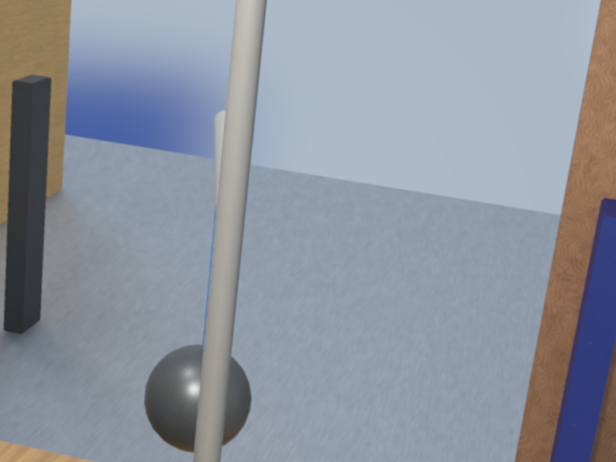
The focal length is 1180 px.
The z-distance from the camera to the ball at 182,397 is 562 millimeters.
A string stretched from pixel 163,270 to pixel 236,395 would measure 3128 millimeters.
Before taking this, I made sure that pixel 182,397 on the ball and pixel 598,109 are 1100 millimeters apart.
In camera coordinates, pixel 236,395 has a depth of 573 millimeters.
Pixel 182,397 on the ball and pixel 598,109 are 1100 millimeters apart.
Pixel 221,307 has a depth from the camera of 450 millimeters.
